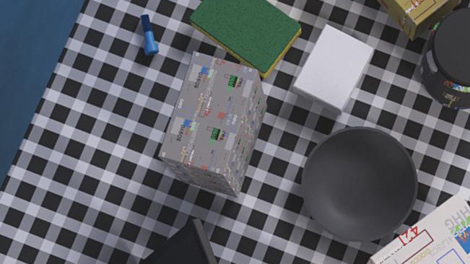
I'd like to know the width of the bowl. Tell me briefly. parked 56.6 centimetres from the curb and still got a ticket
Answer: Around 12.2 centimetres, I'd say.
